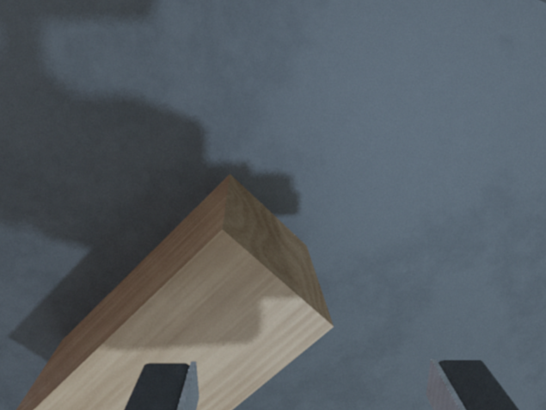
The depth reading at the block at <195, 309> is 5.3 inches.
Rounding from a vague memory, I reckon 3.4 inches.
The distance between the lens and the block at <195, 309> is 5.3 inches.
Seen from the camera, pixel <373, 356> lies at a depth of 9.1 inches.
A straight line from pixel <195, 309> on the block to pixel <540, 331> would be 8.5 inches long.
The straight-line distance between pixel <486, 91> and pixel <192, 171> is 5.7 inches.
